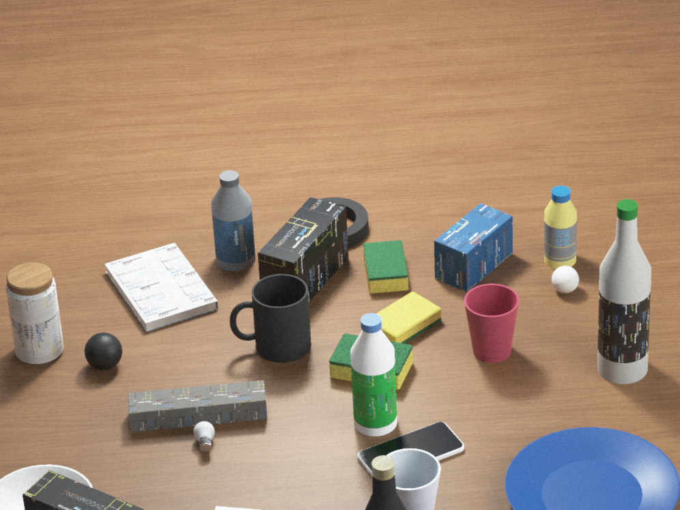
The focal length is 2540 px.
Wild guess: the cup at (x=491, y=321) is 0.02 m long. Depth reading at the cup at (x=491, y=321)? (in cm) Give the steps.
True size ≈ 11.9 cm
Opposite edges: (491, 284), (491, 362)
Apparent size = 362 - 284 = 78 px
Depth = focal length · true size / apparent size = 2540 · 11.9 / 78 = 387.5 cm
